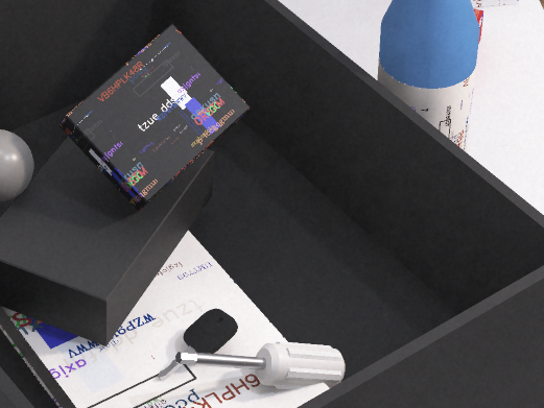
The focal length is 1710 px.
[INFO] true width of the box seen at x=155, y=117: 0.089 meters
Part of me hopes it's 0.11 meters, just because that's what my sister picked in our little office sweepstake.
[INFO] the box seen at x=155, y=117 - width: 0.089 meters
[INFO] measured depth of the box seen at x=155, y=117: 0.993 meters
